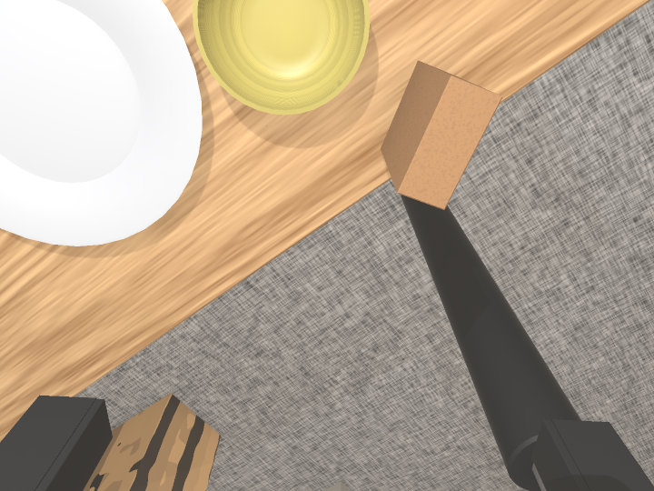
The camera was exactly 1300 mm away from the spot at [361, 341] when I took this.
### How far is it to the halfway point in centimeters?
65 cm.

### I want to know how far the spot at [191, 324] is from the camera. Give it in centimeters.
128.1 cm.

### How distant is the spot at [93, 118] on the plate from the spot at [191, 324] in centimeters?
104.3 cm.

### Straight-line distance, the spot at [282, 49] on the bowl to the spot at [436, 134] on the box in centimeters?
12.5 cm.

